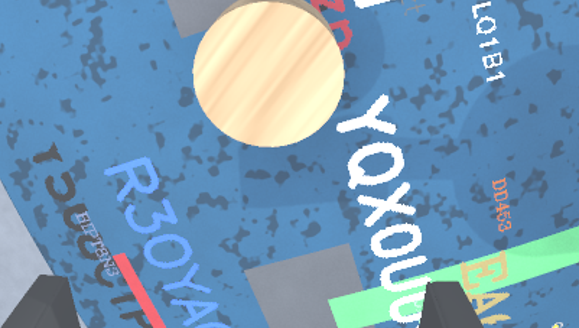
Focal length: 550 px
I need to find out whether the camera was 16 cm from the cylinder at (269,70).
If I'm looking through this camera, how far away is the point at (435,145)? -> 17.3 cm
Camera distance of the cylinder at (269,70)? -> 14 cm
